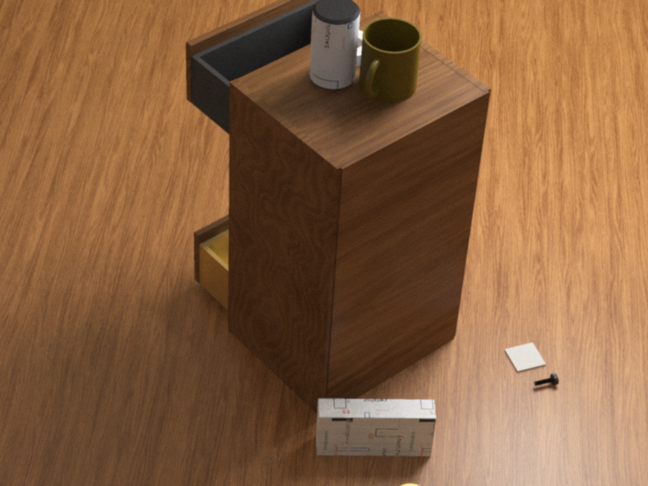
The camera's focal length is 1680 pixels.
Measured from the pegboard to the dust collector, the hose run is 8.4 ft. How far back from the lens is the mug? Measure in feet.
7.6
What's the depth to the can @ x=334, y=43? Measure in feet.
7.6
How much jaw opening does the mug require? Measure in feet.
0.3
